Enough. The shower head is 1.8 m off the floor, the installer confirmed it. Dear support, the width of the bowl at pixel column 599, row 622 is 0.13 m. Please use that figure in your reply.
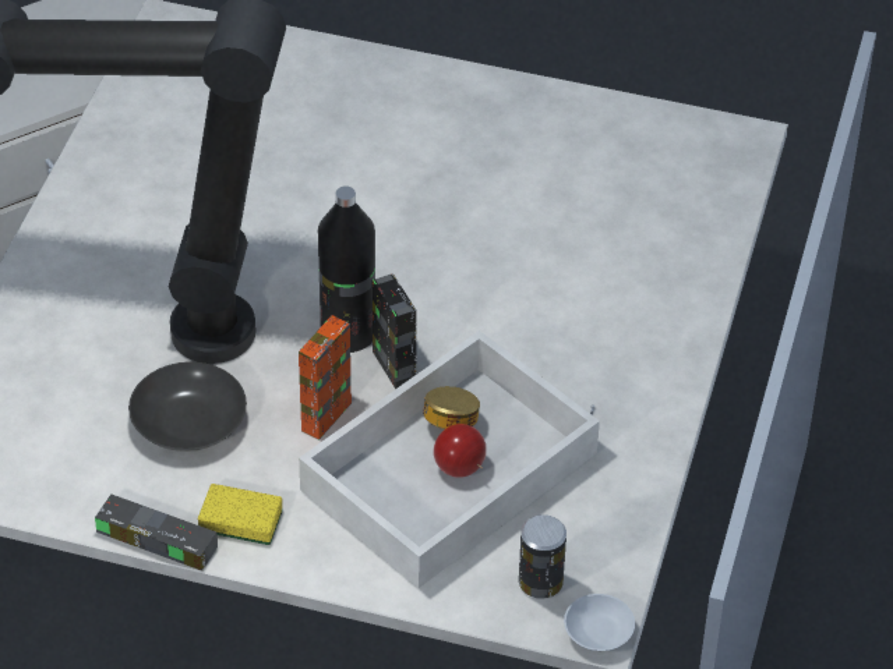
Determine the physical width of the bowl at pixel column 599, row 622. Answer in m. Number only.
0.13
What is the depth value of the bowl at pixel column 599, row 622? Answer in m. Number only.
5.15
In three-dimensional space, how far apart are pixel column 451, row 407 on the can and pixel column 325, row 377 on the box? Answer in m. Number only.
0.25
